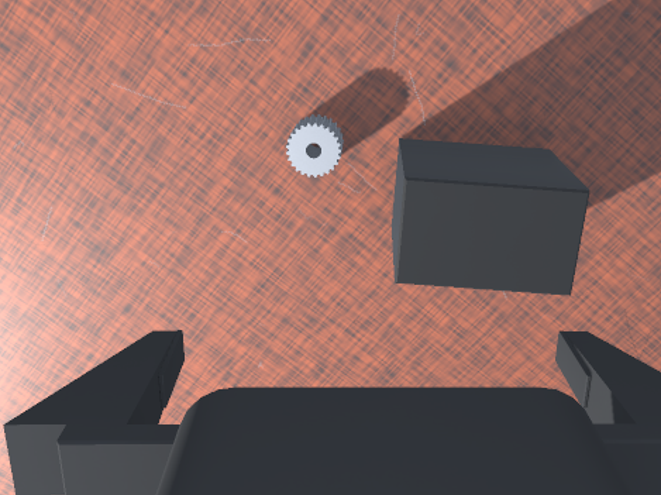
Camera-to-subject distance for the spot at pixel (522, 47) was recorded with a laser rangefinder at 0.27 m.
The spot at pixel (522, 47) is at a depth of 0.27 m.
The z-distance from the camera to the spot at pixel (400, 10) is 0.268 m.
